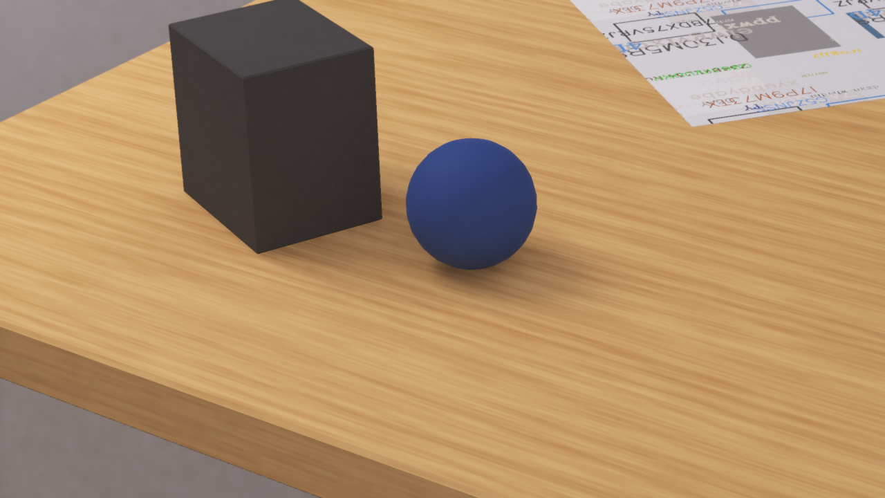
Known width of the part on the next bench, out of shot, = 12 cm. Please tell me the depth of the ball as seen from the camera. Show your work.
True span ≈ 5.6 cm
Endpoints: (406, 204), (536, 204)
Apparent span = 536 - 406 = 130 px
Focal length ≈ 2290 px
Distance = focal length · true span / apparent span = 2290 · 5.6 / 130 = 98.6 cm
